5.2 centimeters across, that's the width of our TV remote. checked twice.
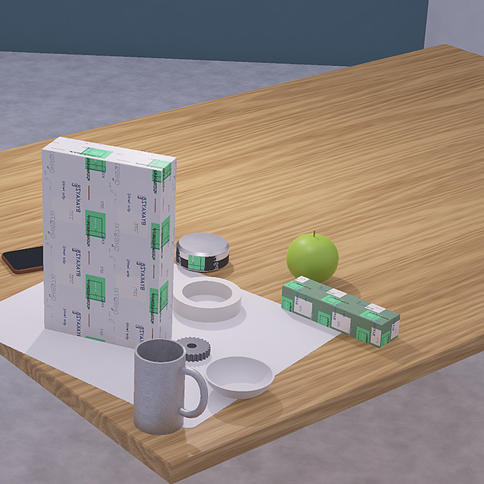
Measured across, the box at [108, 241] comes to 19 centimeters.
